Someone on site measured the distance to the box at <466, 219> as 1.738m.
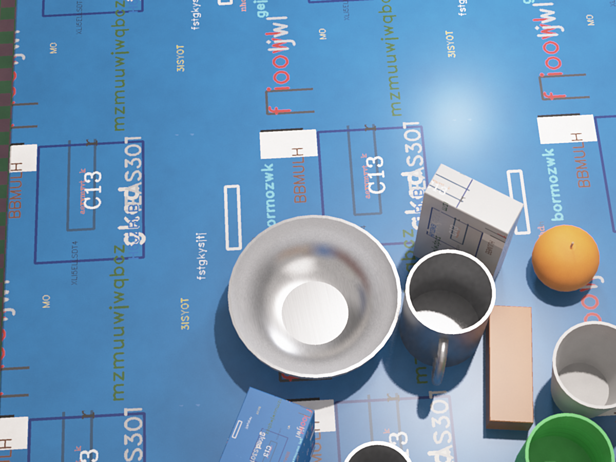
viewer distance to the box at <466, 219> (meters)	1.738
